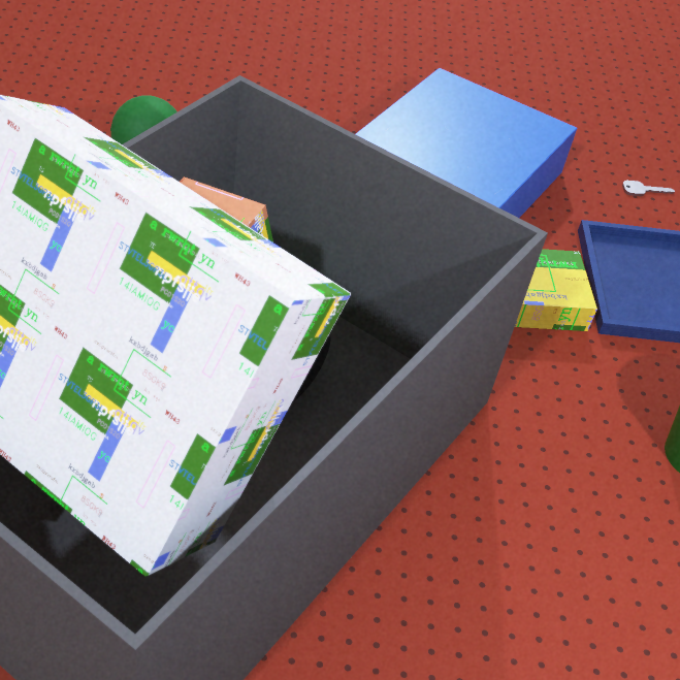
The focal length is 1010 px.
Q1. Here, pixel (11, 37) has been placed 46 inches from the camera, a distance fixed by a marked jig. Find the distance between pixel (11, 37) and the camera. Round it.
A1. 46 inches.

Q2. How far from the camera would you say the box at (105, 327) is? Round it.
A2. 20 inches.

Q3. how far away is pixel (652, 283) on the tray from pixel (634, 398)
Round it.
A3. 6 inches.

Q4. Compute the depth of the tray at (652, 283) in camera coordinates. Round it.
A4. 39 inches.

